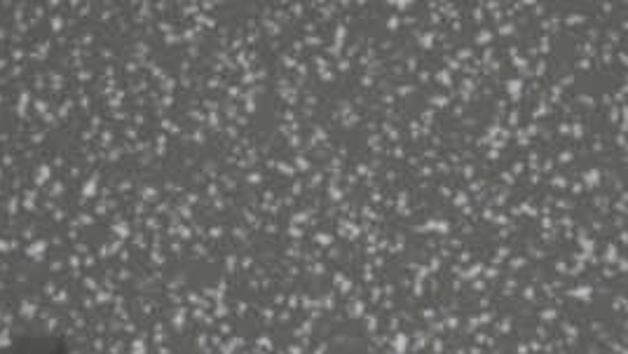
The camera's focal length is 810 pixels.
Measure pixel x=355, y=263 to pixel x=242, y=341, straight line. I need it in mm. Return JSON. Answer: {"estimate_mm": 58}
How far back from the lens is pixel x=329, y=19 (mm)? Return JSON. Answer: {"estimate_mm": 374}
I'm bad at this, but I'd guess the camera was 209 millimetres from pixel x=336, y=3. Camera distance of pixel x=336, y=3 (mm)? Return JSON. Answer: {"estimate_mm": 375}
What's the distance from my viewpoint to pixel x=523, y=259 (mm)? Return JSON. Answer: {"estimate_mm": 342}
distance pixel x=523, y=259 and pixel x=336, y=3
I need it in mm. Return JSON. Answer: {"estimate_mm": 145}
